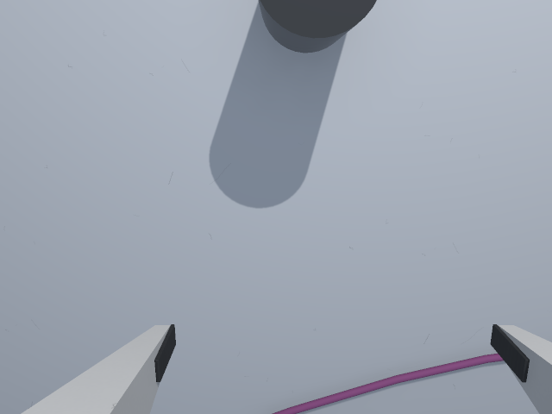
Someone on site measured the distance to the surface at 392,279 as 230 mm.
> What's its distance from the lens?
230 mm
